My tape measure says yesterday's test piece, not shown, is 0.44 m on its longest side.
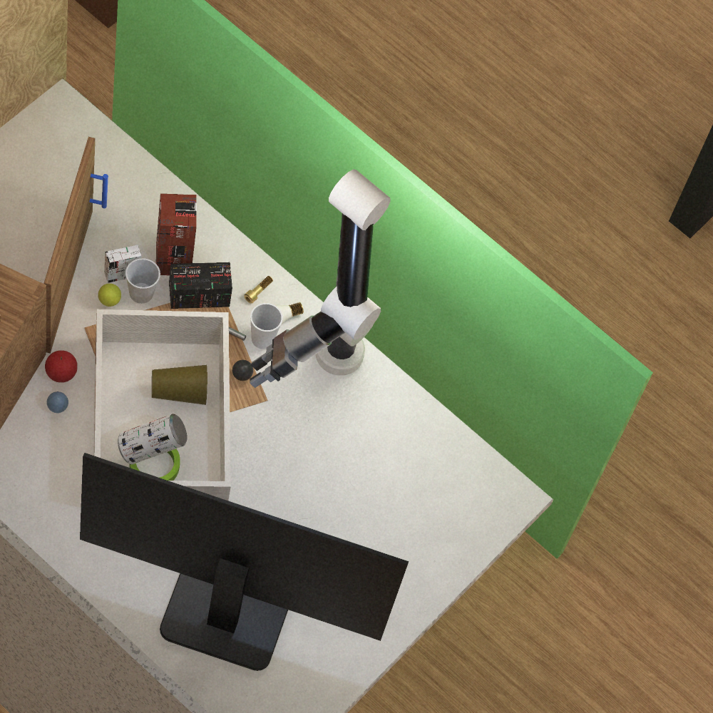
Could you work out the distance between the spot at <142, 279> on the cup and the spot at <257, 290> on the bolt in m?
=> 0.24 m or so.
